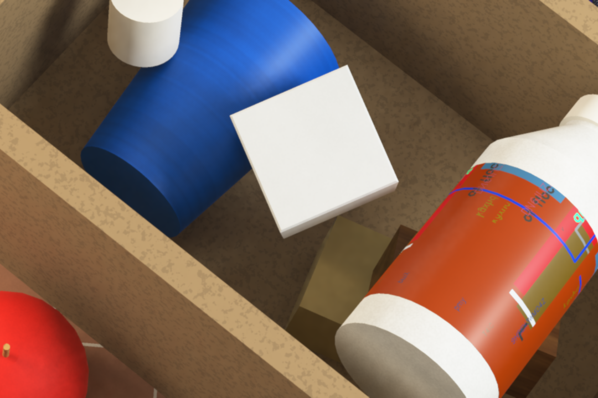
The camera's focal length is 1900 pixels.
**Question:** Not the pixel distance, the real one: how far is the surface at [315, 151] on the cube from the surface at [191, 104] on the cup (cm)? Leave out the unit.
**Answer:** 6.8

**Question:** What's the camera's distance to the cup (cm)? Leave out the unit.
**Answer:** 75.7

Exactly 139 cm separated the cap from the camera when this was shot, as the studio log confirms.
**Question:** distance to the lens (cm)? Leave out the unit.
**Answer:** 139

